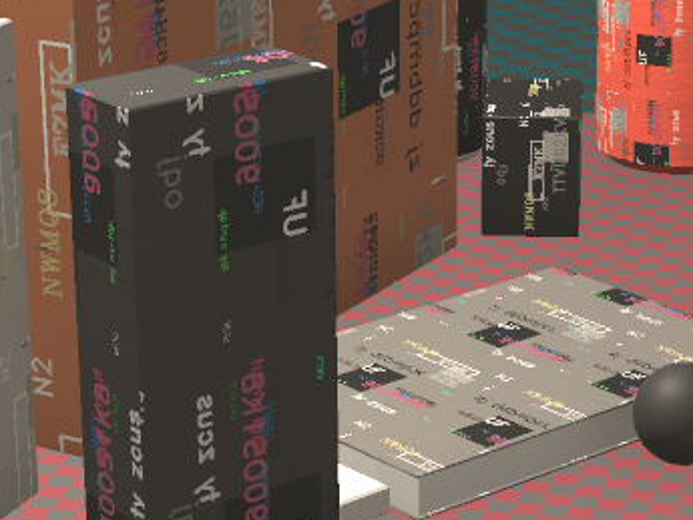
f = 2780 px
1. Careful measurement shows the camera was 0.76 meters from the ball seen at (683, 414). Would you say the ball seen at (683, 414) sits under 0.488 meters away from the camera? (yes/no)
No
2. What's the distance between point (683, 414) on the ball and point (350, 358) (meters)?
0.111 meters
